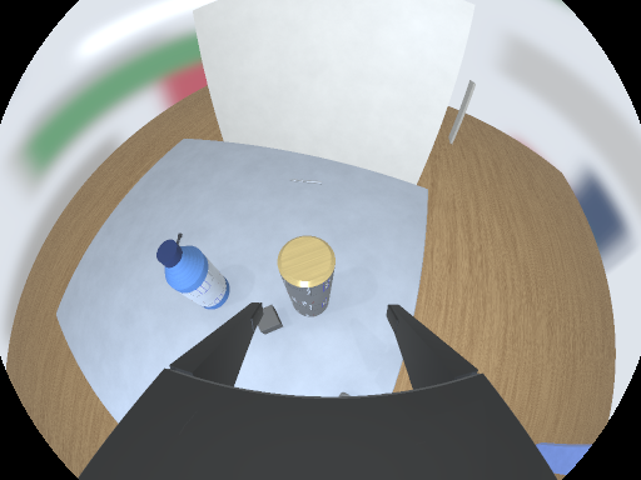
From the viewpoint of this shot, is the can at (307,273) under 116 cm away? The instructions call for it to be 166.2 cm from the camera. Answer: yep
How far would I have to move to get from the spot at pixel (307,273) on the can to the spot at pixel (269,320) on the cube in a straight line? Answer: 12 cm
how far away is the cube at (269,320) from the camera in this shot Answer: 25.6 cm
